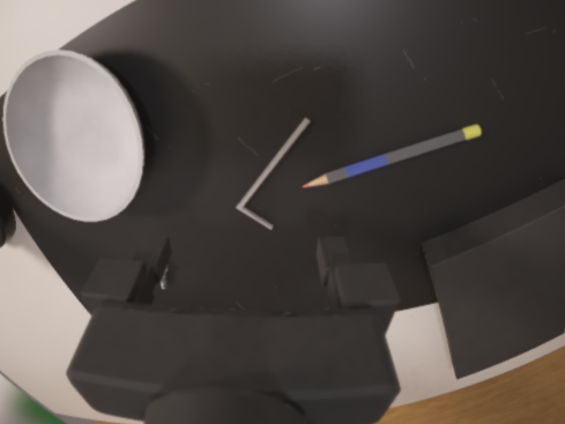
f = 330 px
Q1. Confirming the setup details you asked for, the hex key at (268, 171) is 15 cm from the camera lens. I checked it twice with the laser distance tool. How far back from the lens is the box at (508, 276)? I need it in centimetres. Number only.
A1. 15.2

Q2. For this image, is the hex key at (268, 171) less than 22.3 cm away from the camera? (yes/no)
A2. yes

